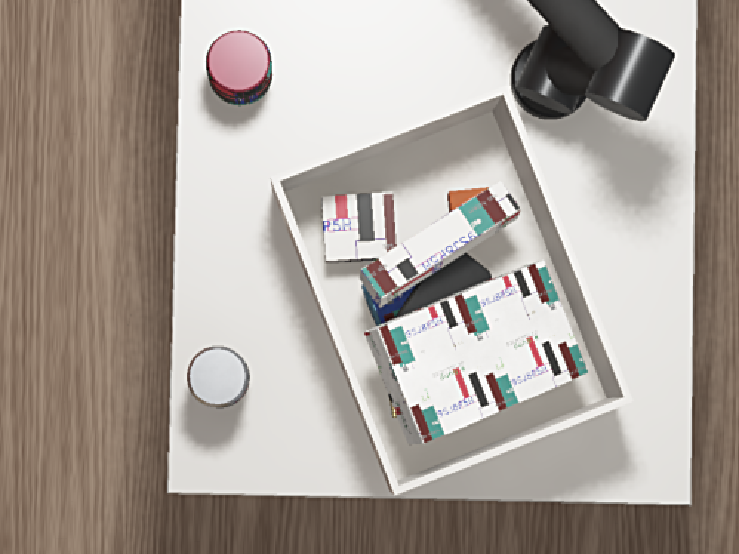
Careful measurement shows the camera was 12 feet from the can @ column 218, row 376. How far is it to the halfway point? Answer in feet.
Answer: Going by the figure you gave, it's 6 feet.
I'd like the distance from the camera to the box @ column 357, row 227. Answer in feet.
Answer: 12.3 feet.
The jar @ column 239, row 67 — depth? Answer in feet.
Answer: That's 12.1 feet.
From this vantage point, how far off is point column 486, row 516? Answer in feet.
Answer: Depth: 15.4 feet.
